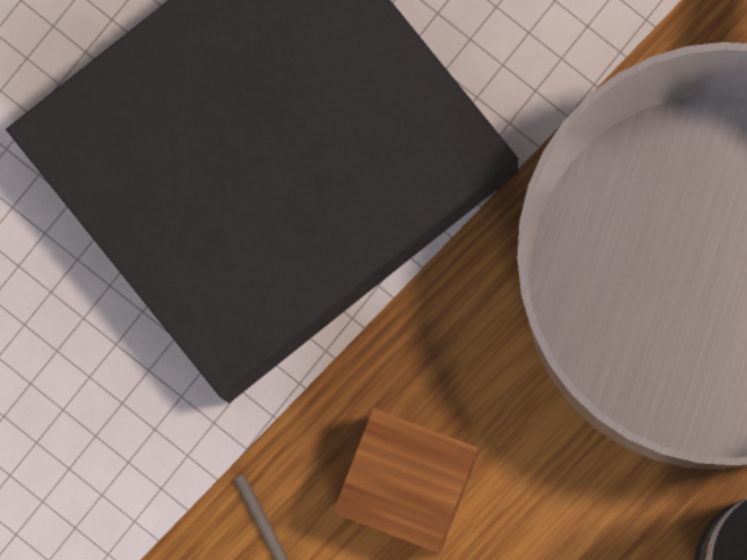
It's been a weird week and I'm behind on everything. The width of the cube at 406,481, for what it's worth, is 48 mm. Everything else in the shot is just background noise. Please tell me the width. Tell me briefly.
48 mm

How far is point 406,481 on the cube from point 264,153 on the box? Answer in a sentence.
It comes to 151 mm.

